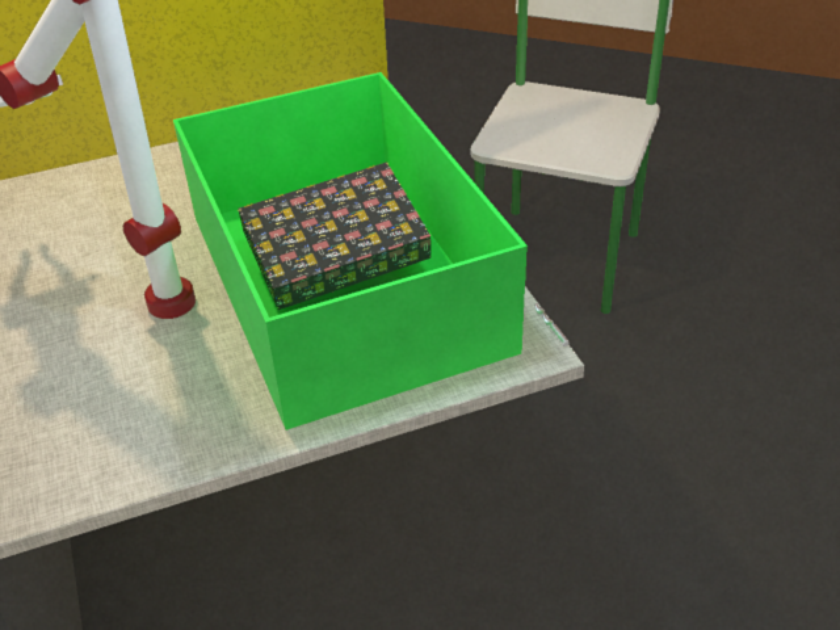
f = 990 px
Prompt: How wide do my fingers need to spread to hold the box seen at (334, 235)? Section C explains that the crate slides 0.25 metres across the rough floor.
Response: 0.3 metres.

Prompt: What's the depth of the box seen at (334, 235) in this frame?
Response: 1.7 metres.

